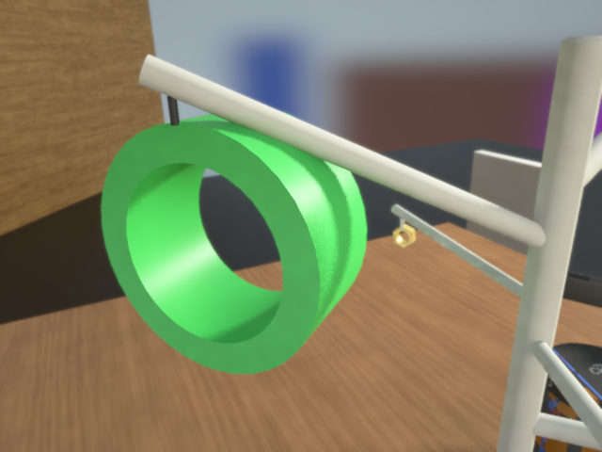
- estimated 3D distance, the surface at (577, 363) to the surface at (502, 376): 20.4 cm
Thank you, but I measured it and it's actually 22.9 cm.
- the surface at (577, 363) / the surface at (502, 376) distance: 22.9 cm
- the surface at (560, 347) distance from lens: 42.4 cm
